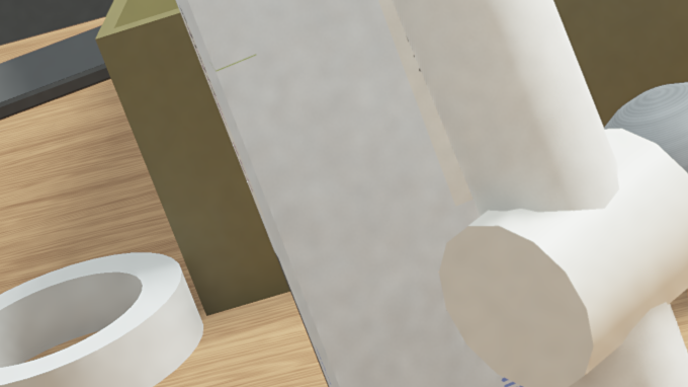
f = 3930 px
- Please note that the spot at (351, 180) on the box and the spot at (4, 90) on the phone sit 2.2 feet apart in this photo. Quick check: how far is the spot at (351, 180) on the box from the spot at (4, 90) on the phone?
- 2.2 feet
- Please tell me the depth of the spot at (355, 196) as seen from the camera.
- approx. 4.1 feet
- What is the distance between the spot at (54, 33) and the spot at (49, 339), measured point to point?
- approx. 1.5 feet
